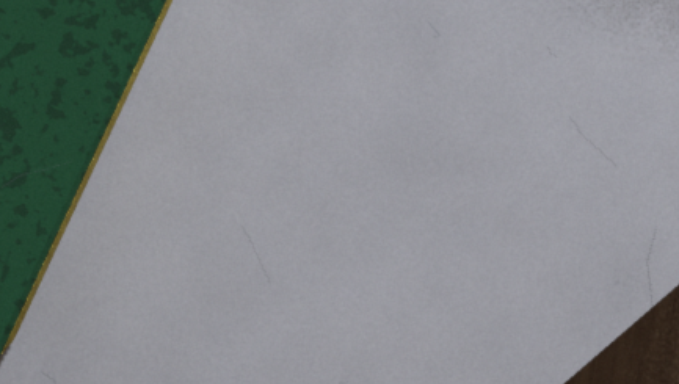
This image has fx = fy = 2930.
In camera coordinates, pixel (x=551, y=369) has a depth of 56.7 centimetres.
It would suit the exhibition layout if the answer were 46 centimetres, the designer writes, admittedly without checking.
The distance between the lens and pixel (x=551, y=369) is 56.7 centimetres.
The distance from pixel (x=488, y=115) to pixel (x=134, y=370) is 8.4 centimetres.
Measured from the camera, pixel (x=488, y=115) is 56.5 centimetres away.
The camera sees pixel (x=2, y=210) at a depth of 52.2 centimetres.
